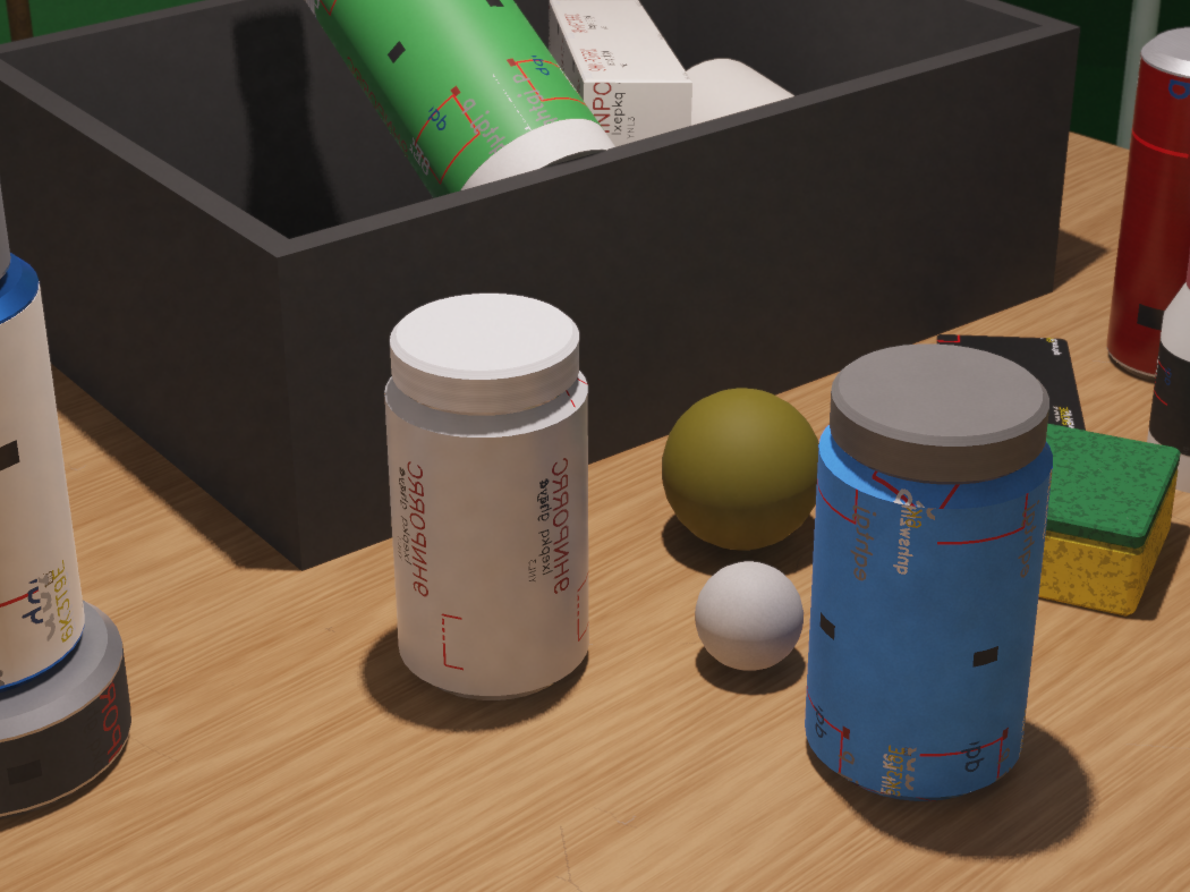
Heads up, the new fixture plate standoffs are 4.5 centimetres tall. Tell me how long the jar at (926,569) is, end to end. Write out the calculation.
Depth ~ 64.7 cm
Opposite edges: (917, 801), (941, 344)
Size in the image = sqrt((941 - 917)**2 + (801 - 344)**2) = 458 px
Focal length ~ 2220 px
Physical size = depth * size in the image / focal length = 64.7 * 458 / 2220 = 13.3 cm
